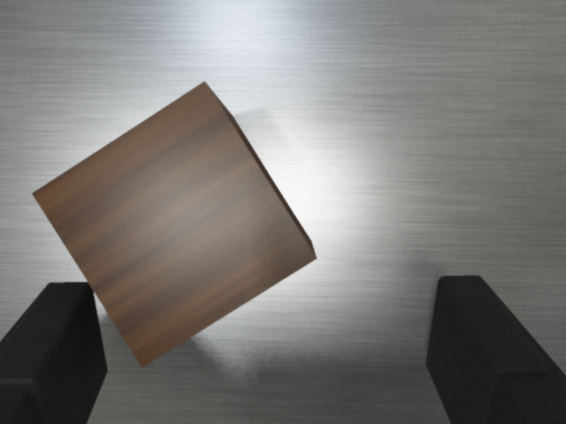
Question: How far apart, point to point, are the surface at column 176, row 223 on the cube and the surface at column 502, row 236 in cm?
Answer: Approximately 7.9 cm.

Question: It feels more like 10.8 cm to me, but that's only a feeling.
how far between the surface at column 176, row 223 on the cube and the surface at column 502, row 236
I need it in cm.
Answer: Somewhere around 7.9 cm.

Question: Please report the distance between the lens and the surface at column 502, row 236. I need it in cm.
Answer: 12.2 cm from the camera.

